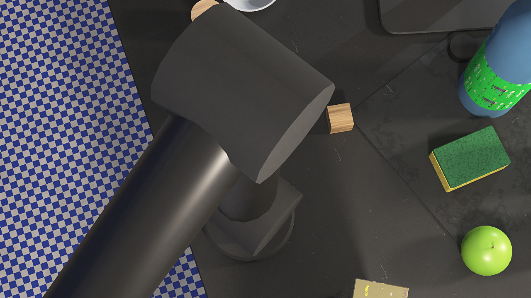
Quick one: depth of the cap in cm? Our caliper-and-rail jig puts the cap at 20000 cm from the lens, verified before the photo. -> About 116.1 cm, going by the photo. Is 20000 cm a typo?
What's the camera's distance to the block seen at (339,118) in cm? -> 112.5 cm
